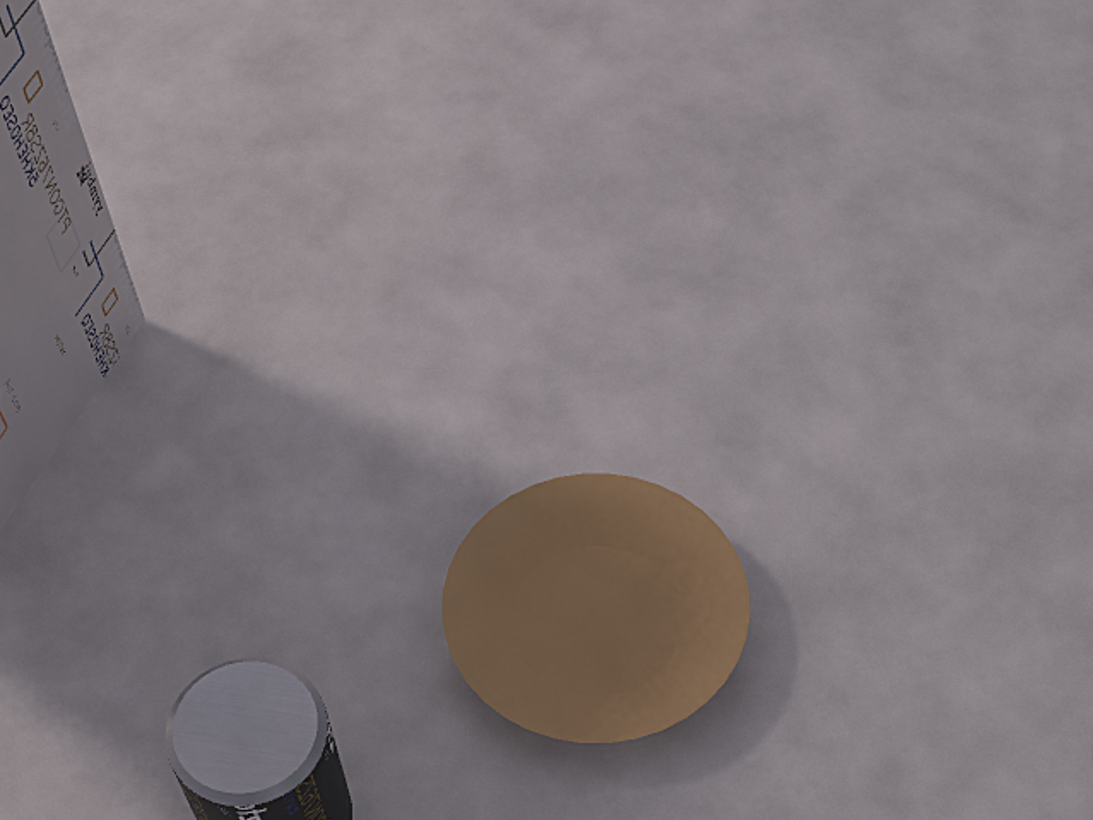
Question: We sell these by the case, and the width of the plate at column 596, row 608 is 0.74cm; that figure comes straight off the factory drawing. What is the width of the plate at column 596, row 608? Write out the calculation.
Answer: 0.74cm can't be right, so I'll go by the picture.
Distance ≈ 101.4 cm
Opposite edges: (442, 608), (748, 608)
Span in pixels = 748 - 442 = 306 px
Focal length ≈ 1960 px
Physical span = distance * span in pixels / focal length = 101.4 * 306 / 1960 = 15.8 cm
